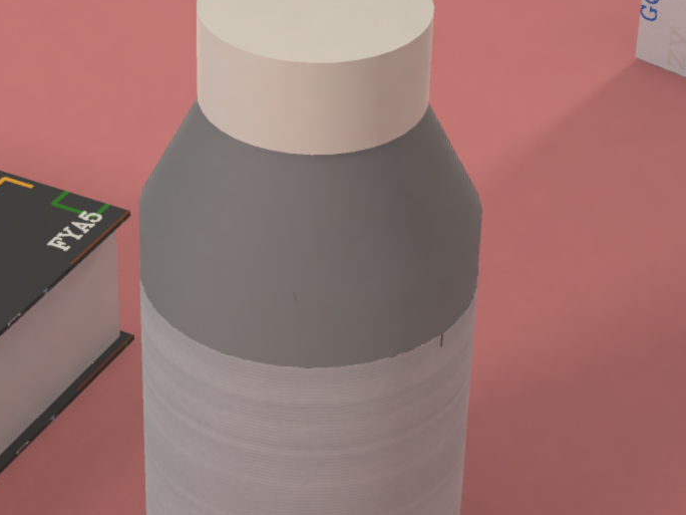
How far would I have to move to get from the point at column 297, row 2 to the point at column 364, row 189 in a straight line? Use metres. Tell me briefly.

Estimated: 0.025 metres.

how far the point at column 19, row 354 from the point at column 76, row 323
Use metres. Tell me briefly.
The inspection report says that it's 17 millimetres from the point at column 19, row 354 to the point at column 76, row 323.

0.017 metres, as you mentioned.

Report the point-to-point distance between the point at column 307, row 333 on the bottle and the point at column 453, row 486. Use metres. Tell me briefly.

Straight line: 0.043 metres.

